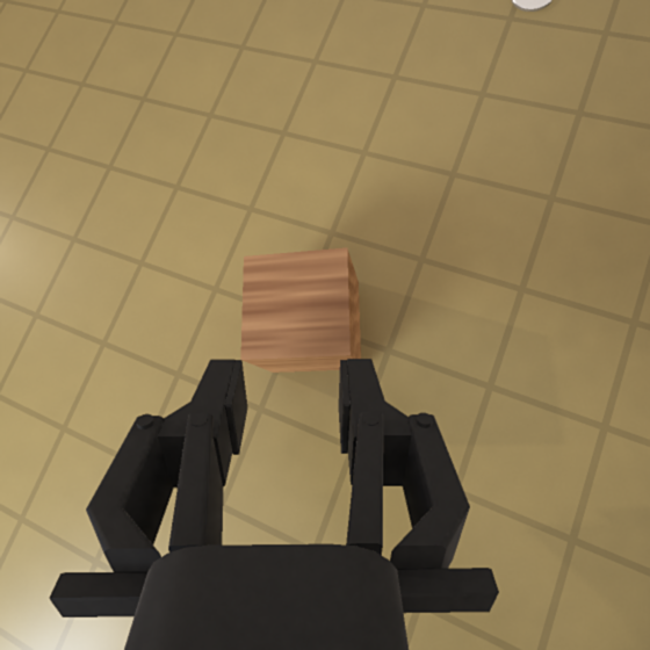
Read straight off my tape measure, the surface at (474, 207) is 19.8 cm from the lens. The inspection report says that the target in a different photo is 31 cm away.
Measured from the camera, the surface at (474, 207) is 19.8 cm away.
